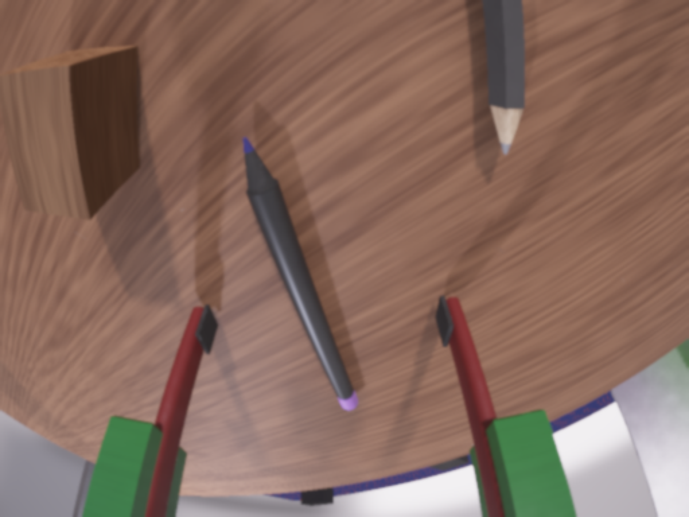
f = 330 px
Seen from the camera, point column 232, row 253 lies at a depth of 10.6cm.
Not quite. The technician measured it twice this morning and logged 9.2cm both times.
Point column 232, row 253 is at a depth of 9.2cm.
